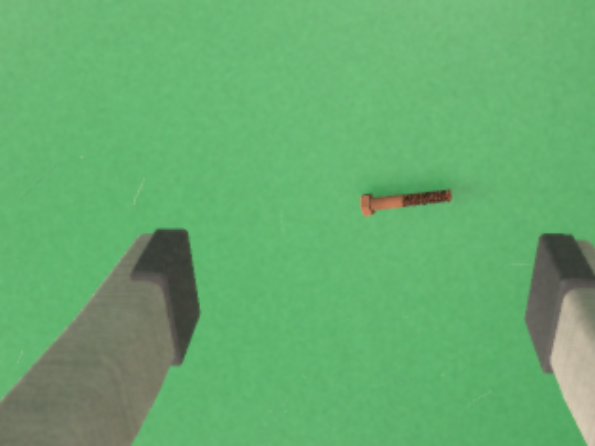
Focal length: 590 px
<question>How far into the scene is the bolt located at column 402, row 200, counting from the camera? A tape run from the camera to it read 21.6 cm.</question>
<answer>21.6 cm.</answer>
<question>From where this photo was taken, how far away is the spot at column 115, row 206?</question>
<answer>26.7 cm.</answer>
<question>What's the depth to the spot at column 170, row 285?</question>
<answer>10.4 cm.</answer>
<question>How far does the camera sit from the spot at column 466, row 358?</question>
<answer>28.7 cm.</answer>
